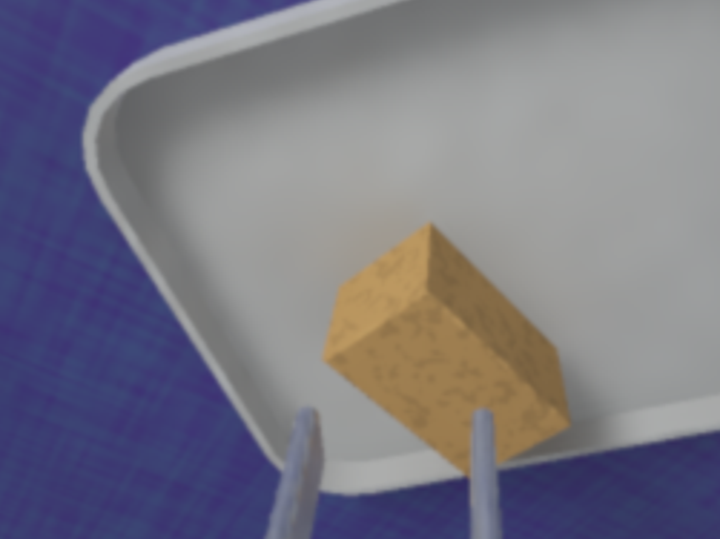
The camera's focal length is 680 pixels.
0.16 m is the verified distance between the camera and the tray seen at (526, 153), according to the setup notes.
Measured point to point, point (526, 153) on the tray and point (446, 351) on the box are 0.051 m apart.
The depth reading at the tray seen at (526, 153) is 0.16 m.
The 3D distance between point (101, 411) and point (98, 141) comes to 0.106 m.
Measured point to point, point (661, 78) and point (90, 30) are 0.13 m apart.
